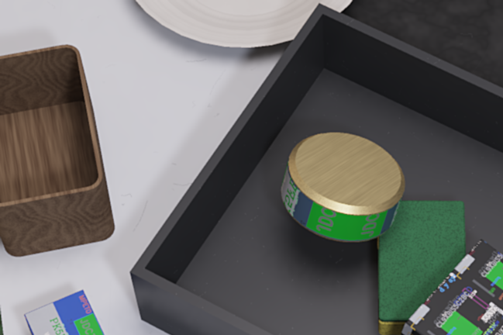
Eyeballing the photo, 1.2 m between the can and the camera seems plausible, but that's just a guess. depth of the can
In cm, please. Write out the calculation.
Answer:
Actual size ≈ 8.3 cm
Endpoints: (286, 167), (398, 206)
Size in the image = sqrt((398 - 286)^2 + (206 - 167)^2) = 119 px
Focal length ≈ 1760 px
Distance from the camera = focal length * actual size / size in the image = 1760 * 8.3 / 119 = 122.8 cm
